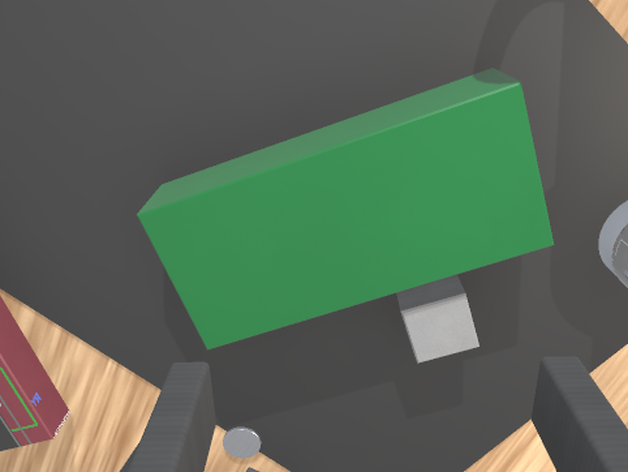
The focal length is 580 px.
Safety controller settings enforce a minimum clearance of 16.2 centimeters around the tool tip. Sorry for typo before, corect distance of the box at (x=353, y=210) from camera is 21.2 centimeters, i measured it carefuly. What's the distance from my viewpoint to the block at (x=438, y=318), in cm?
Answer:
around 24 centimeters
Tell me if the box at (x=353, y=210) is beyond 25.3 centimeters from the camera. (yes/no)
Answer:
no
